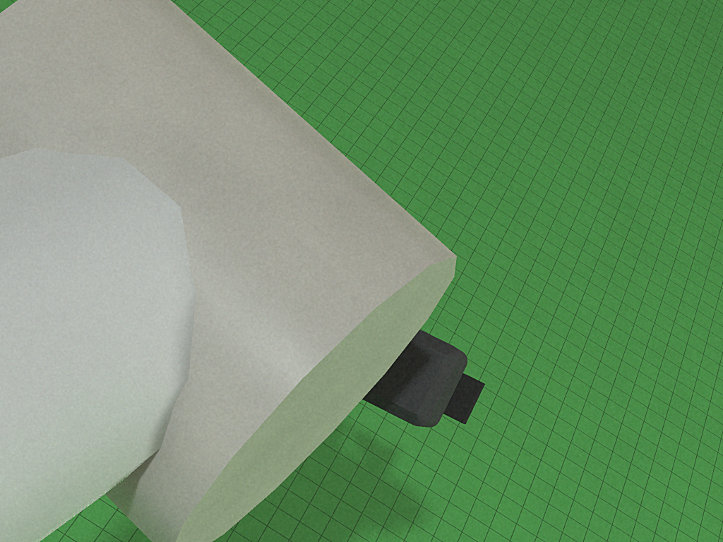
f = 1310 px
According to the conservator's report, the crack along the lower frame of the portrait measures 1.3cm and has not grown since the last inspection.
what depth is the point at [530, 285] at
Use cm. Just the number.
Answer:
112.5
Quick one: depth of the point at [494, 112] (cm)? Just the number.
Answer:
127.2
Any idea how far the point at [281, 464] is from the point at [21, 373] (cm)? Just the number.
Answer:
11.1
